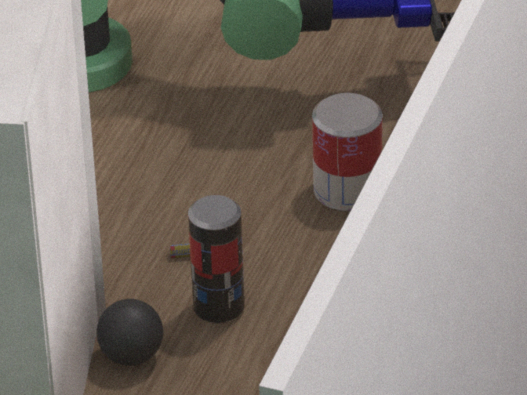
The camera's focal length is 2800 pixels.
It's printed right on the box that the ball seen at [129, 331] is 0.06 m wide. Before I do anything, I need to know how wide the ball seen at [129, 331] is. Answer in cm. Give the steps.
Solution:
True span = 6.0 cm (from the question)
There's nothing to calculate: the width is 6.0 cm.
